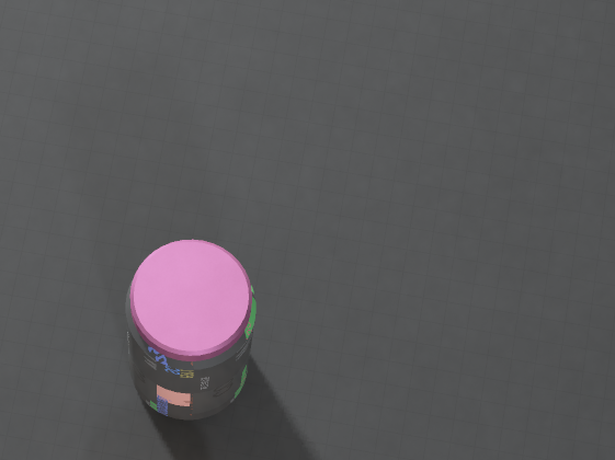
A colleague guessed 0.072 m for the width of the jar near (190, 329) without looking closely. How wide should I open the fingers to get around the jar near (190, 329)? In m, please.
0.069 m
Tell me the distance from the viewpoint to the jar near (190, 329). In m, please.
1.018 m
